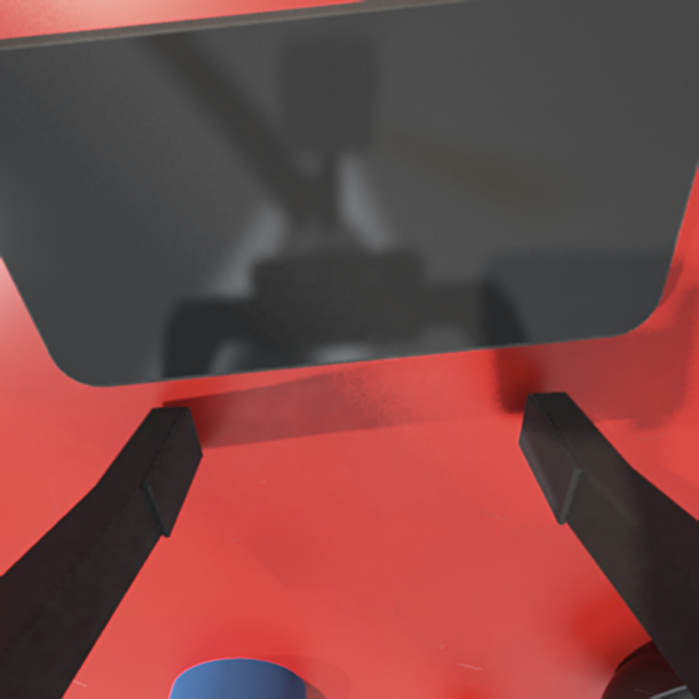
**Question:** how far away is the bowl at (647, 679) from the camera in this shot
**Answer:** 179 millimeters

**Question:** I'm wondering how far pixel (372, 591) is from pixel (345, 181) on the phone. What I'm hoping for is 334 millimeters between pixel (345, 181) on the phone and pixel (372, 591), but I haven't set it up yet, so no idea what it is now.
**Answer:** 155 millimeters

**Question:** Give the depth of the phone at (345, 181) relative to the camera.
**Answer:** 89 millimeters

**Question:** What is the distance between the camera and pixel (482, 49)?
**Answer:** 79 millimeters

